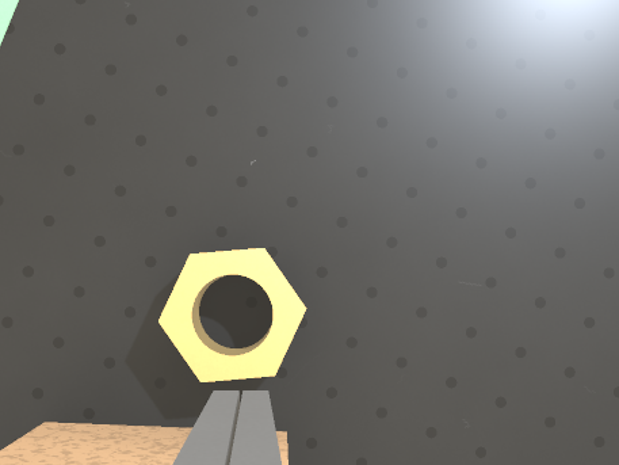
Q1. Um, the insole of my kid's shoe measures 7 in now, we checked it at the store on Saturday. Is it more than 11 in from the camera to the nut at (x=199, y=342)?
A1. No.

